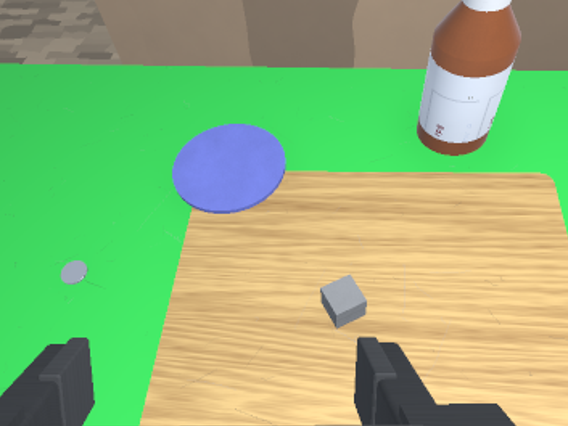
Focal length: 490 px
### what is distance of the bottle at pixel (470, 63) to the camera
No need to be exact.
34 centimeters from the camera.

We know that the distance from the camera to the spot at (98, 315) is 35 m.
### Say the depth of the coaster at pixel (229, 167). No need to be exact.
Approximately 42 centimeters.

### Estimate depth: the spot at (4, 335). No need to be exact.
Approximately 35 centimeters.

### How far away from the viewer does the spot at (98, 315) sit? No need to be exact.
It looks closer to 35 centimeters, so I'd double-check that 35 m.

